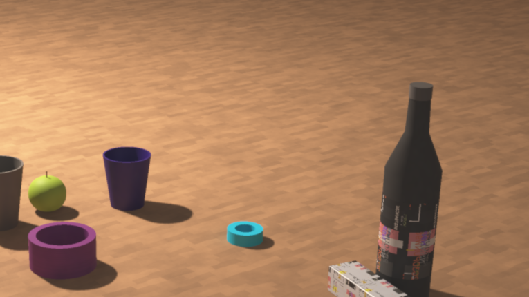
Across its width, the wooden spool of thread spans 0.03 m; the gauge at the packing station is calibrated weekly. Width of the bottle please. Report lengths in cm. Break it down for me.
Distance from the camera ≈ 146.7 cm
Endpoints: (383, 188), (439, 194)
Size in pixels = √((439 - 383)² + (194 - 188)²) = 56 px
Focal length ≈ 1110 px
Physical size = distance from the camera · size in pixels / focal length = 146.7 · 56 / 1110 = 7.4 cm
